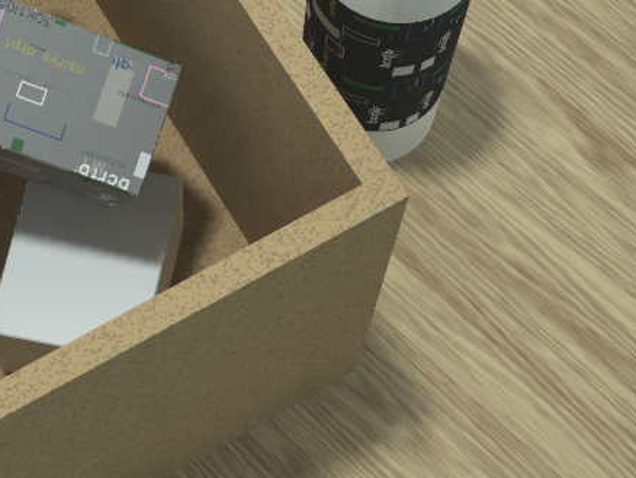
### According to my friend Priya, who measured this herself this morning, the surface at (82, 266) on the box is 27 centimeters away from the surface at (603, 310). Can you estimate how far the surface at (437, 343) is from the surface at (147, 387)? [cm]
Approximately 22.6 centimeters

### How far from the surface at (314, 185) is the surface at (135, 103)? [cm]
Approximately 8.9 centimeters

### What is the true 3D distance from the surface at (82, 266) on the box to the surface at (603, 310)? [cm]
27 centimeters

